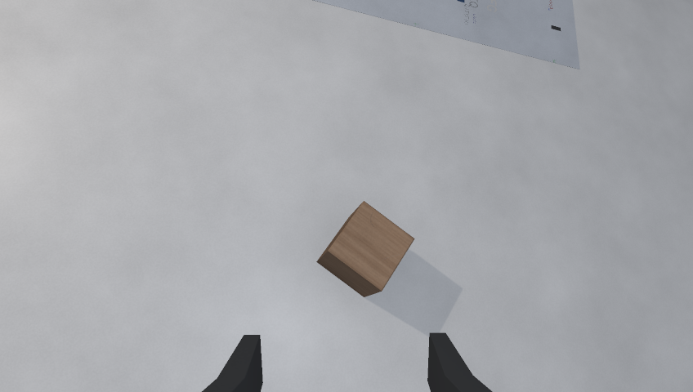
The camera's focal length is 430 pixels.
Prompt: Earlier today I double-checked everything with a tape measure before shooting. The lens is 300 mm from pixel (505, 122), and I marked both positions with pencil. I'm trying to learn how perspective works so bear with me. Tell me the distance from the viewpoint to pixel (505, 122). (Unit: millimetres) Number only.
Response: 300

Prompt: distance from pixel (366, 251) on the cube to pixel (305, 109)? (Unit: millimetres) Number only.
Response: 103

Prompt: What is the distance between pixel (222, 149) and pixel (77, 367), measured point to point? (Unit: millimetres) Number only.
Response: 126

